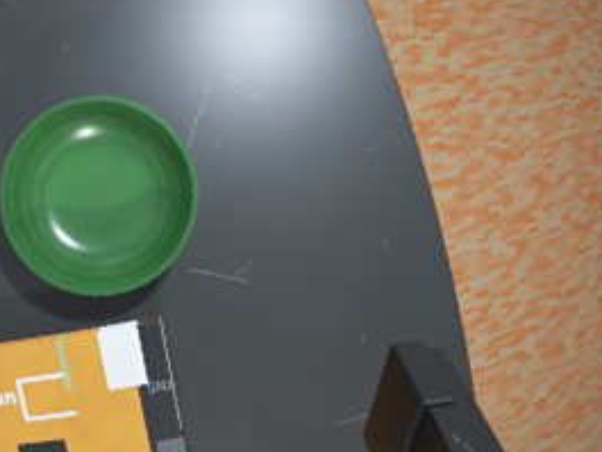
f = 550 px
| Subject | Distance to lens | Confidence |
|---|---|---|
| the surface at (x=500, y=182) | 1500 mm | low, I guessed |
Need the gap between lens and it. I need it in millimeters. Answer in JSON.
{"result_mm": 1073}
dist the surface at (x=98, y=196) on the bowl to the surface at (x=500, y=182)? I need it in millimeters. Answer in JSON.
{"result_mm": 951}
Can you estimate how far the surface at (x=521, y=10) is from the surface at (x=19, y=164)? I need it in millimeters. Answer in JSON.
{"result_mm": 1158}
